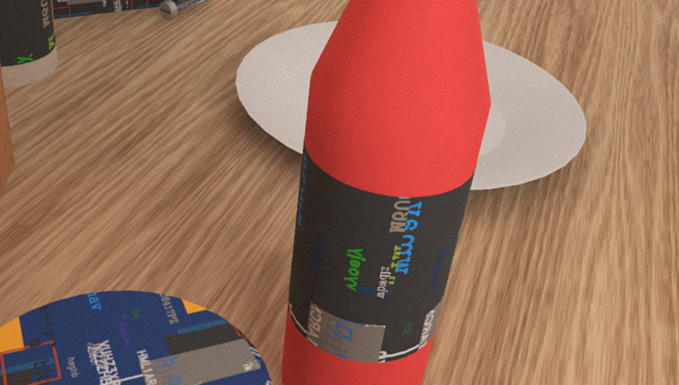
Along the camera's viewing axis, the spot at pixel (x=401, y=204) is 0.249 m out.
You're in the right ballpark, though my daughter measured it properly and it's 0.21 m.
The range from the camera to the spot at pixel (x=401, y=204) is 0.21 m.
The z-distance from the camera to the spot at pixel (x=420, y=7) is 0.19 m.
